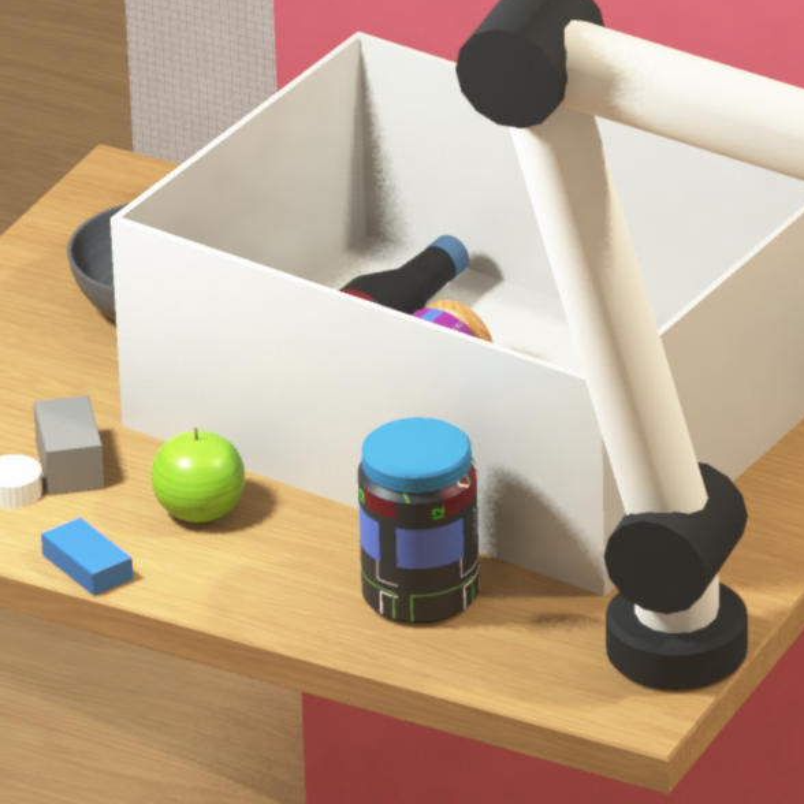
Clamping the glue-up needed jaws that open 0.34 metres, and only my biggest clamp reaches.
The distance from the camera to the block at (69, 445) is 5.02 metres.
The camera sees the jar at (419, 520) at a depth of 4.86 metres.
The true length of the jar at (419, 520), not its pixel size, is 0.14 metres.
